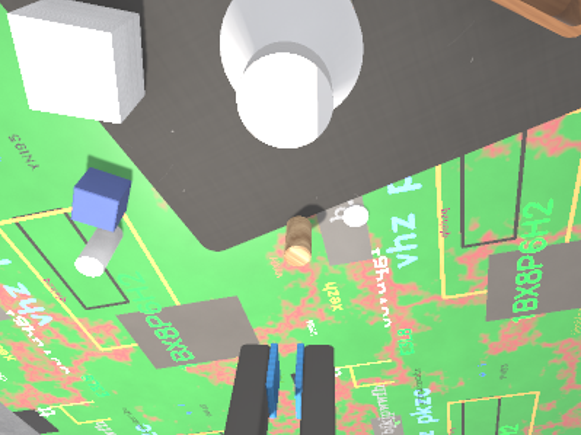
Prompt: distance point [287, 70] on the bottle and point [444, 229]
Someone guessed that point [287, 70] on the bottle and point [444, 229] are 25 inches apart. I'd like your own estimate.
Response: Approximately 11.6 inches.

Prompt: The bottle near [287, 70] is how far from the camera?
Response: Approximately 5.2 inches.

